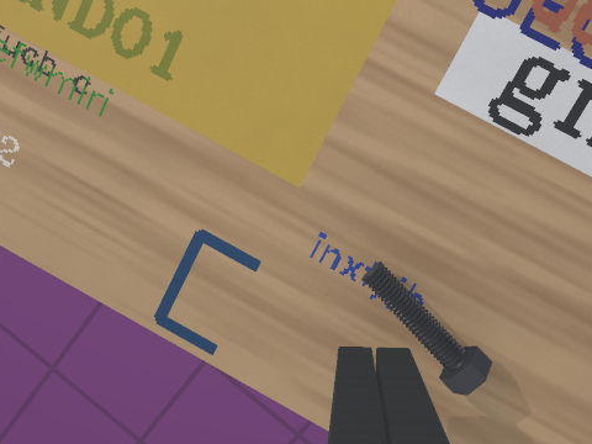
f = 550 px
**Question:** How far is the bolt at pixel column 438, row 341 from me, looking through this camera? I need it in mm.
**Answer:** 149 mm.

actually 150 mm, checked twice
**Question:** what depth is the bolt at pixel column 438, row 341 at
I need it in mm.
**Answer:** 150 mm.

